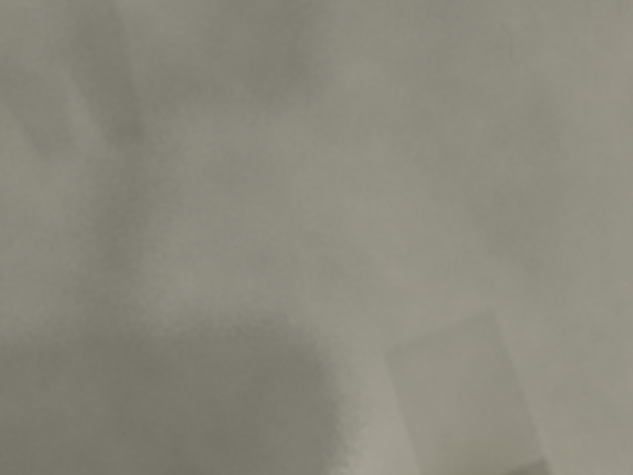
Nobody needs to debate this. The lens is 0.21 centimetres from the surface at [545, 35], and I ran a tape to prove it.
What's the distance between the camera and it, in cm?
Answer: About 19.2 centimetres, going by the photo. Is 0.21 centimetres a typo?
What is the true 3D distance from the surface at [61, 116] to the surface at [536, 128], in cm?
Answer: 13.4 centimetres
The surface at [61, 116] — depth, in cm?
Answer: 17.1 centimetres
